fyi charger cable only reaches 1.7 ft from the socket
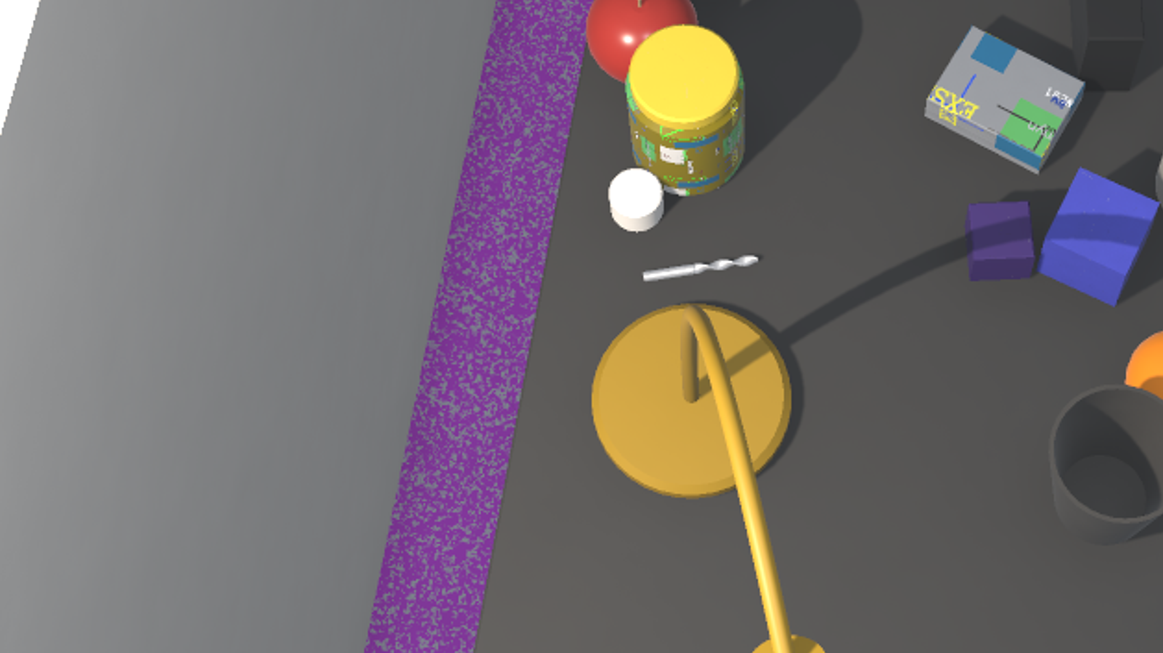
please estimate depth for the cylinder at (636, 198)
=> Around 5.6 ft
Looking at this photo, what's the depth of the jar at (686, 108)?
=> Around 5.4 ft
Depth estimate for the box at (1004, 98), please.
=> Around 5.7 ft
